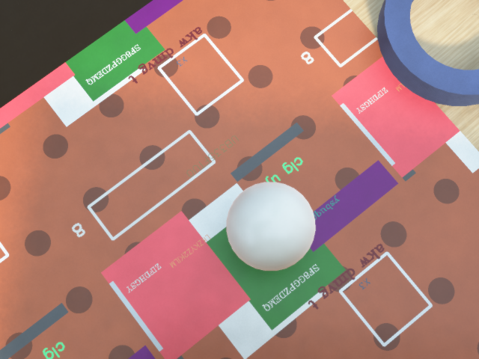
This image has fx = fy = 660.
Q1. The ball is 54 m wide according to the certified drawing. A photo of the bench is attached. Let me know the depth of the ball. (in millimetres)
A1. 392 millimetres

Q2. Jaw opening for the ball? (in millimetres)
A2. I think there's been a mix-up: it looks like 54 millimetres, not 54 m.

